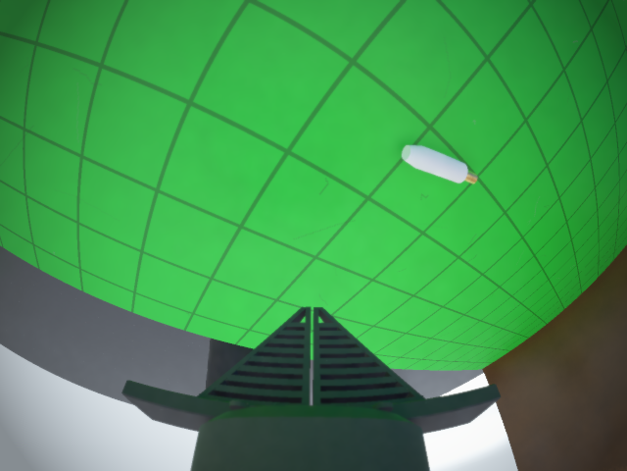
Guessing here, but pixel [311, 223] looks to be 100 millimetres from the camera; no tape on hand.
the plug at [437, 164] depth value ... 102 millimetres
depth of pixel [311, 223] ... 128 millimetres
